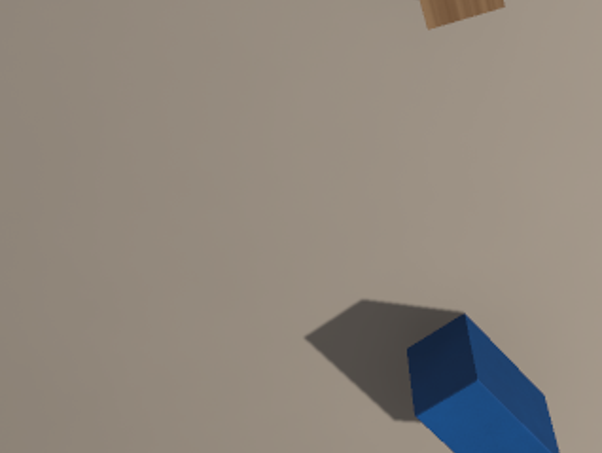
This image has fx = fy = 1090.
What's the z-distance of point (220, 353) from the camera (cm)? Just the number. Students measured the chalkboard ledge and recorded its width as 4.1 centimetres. 50
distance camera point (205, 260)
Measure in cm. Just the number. 47.1
